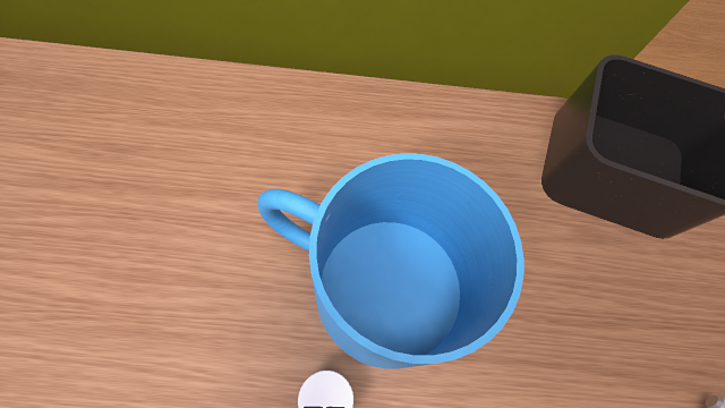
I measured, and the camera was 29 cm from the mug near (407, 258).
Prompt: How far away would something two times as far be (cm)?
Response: Going by the figure you gave, it's 58 cm.

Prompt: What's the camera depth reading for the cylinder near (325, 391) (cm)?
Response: It's 23.5 cm away.

